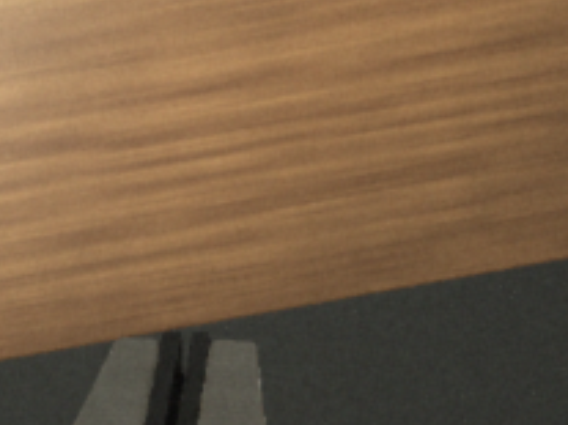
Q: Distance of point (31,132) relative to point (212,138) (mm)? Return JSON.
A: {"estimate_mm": 49}
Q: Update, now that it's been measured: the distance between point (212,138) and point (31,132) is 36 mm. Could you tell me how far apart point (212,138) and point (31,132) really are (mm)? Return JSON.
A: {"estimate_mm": 36}
